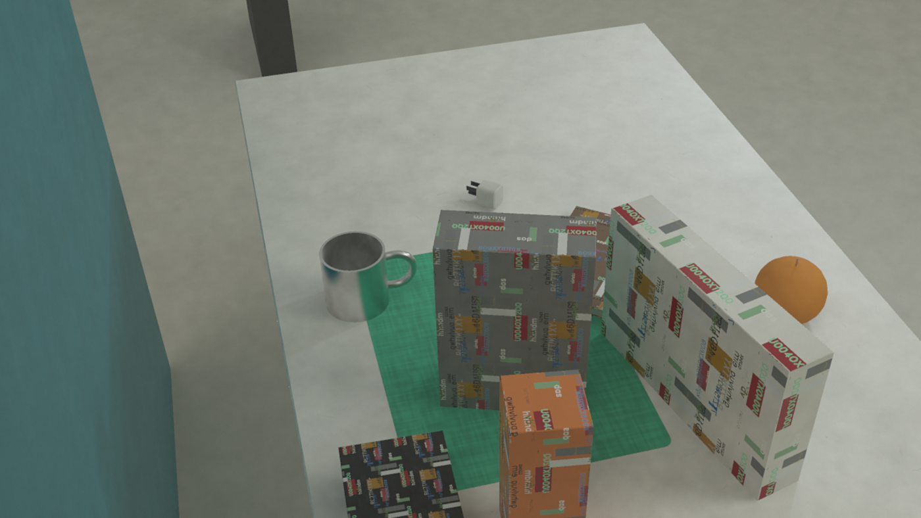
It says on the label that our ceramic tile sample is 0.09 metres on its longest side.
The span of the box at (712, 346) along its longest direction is 0.297 metres.
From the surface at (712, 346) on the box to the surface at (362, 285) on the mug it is 0.414 metres.
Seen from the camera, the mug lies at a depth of 1.224 metres.
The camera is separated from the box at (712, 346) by 1.026 metres.
